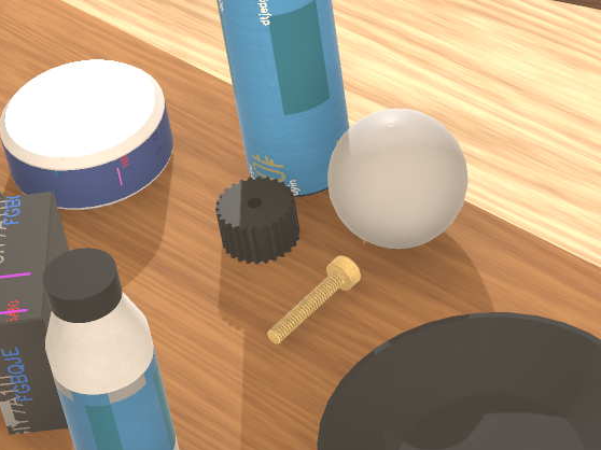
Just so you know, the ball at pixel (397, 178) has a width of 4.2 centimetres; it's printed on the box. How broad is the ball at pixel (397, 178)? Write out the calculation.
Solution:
Actual span: about 4.2 cm, as given
Answer: 4.2 cm
